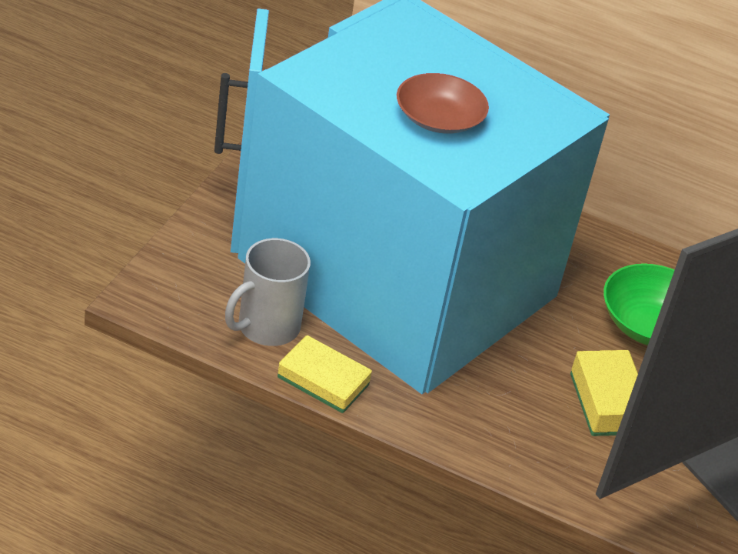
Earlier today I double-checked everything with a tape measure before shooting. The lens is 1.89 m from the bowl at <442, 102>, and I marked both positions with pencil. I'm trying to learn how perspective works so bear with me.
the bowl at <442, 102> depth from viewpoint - 1.89 m.
